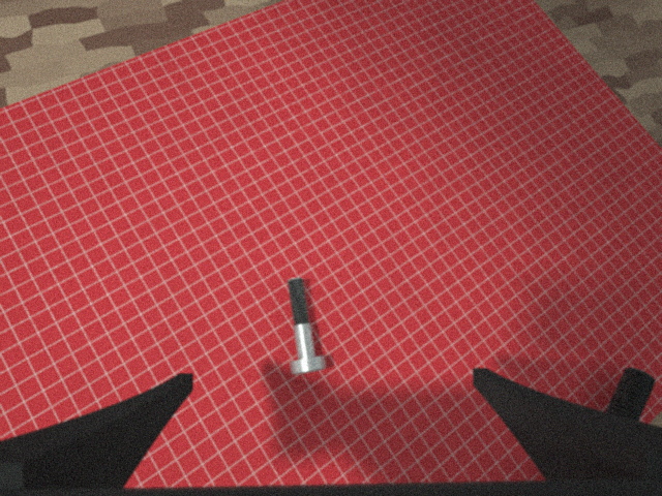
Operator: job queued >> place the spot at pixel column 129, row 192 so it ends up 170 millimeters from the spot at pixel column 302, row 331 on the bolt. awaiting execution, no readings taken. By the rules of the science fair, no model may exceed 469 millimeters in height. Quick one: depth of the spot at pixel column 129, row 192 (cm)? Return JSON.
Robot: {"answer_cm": 23.6}
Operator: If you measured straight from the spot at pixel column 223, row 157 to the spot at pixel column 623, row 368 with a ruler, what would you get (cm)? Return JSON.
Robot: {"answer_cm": 28.9}
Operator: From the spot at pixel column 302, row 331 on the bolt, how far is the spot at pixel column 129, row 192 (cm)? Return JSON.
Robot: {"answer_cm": 13.2}
